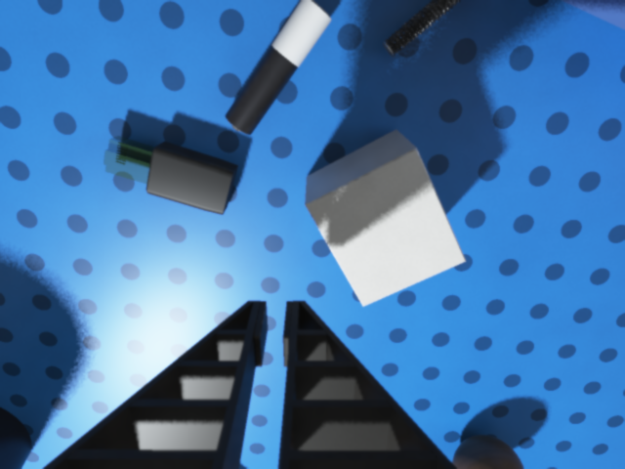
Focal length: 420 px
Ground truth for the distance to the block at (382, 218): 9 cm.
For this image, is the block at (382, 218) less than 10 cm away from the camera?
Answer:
Yes.
